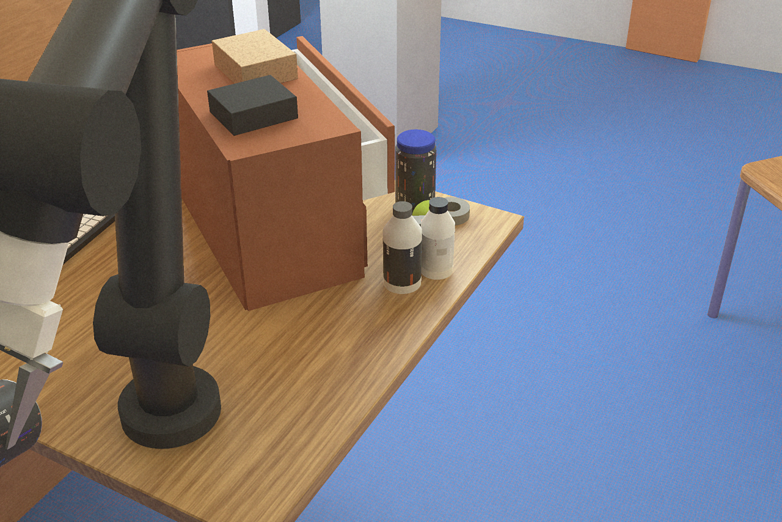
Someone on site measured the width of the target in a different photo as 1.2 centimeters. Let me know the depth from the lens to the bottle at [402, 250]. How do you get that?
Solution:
Physical size ≈ 5.9 cm
Edge pixels: (383, 247), (421, 247)
Size in pixels = 421 − 383 = 38 px
Focal length ≈ 950 px
Distance from the camera = focal length × physical size / size in pixels = 950 × 5.9 / 38 = 147.5 cm
